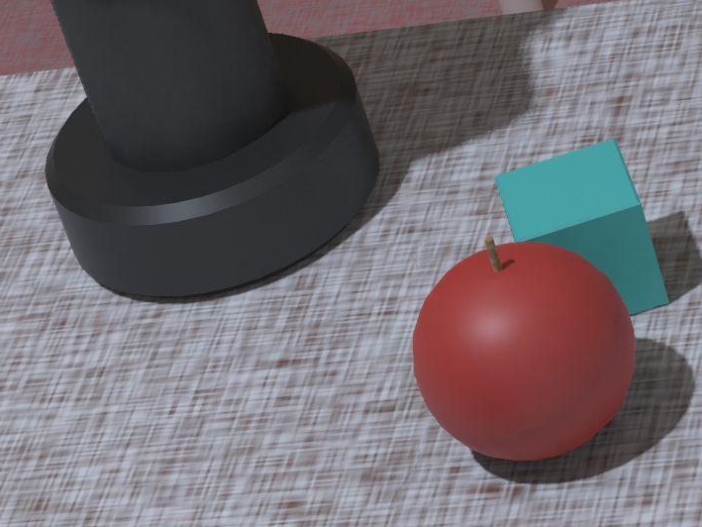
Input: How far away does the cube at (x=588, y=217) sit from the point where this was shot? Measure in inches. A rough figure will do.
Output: Somewhere near 42in.
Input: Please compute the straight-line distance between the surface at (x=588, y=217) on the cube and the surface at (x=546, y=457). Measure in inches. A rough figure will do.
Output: They're about 3in apart.
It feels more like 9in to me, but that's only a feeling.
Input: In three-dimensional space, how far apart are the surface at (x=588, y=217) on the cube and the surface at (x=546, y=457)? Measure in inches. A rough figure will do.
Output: That's roughly 3in.
